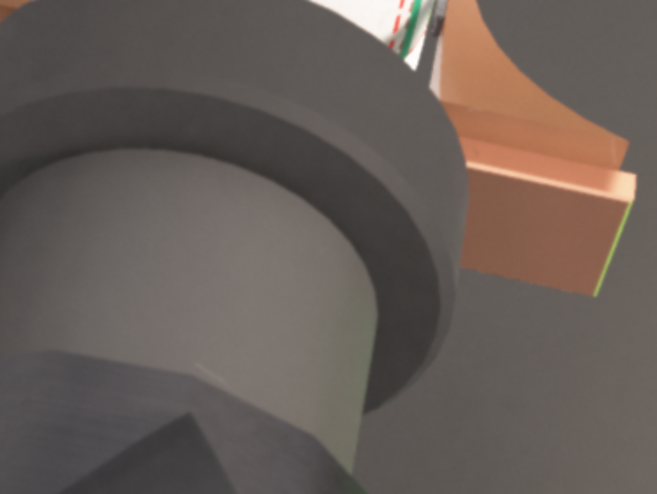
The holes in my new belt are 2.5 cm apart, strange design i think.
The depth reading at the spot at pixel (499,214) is 35 cm.
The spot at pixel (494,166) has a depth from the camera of 34.3 cm.
